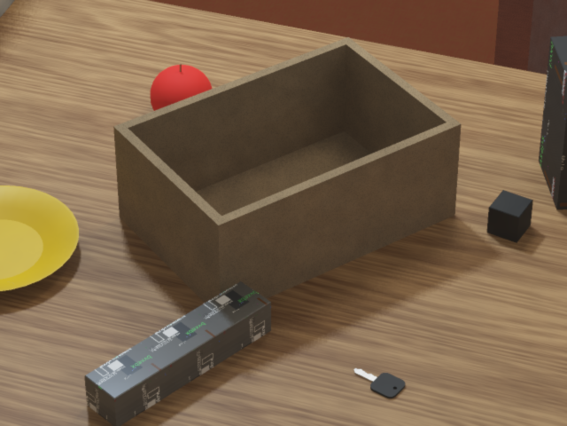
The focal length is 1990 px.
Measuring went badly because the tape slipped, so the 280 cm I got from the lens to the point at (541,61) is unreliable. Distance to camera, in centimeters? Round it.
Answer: 355
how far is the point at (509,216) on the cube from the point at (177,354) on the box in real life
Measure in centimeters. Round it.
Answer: 41
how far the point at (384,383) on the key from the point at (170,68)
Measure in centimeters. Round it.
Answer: 51
